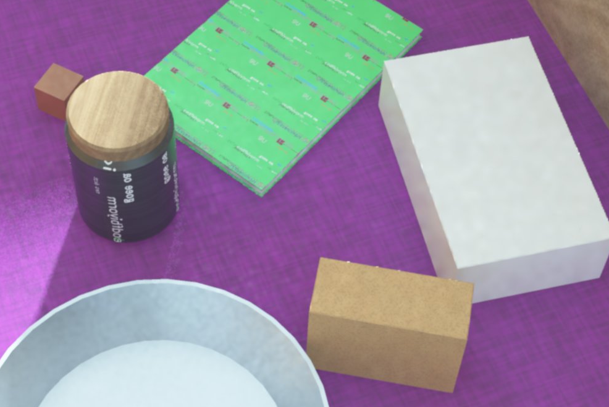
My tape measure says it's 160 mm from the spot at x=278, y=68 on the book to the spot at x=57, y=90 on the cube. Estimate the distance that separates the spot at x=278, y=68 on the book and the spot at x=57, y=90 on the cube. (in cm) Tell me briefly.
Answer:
I get 16 centimeters.
